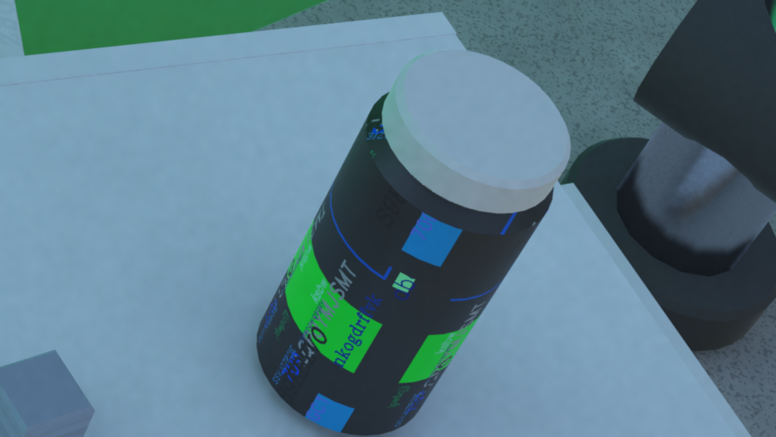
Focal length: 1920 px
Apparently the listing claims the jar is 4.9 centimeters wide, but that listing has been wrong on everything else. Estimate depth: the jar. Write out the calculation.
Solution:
Actual size: about 6.2 cm
Edges: (325, 198), (497, 288)
Size in the image = sqrt((497 - 325)^2 + (288 - 198)^2) = 194 px
Depth = focal length * actual size / size in the image = 1920 * 6.2 / 194 = 61.4 cm
